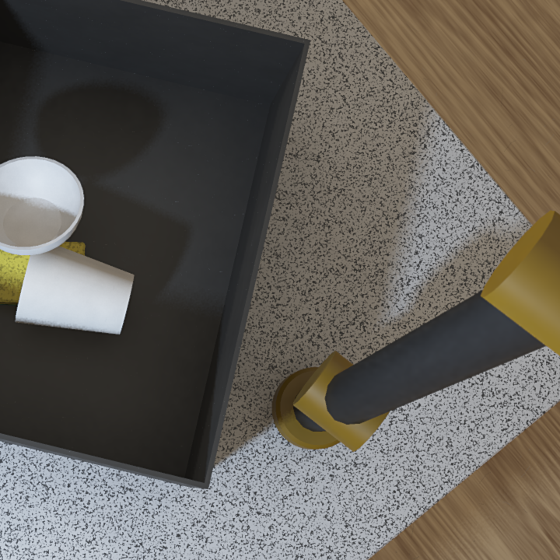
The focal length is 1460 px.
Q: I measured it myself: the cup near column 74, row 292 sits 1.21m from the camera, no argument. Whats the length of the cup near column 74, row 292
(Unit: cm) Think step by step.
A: Distance = 121.0 cm (given)
Edges: (23, 281), (127, 304)
Span in pixels = √((127 - 23)² + (304 - 281)²) = 107 px
True span = distance × span in pixels / focal length = 121.0 × 107 / 1460 = 8.9 cm
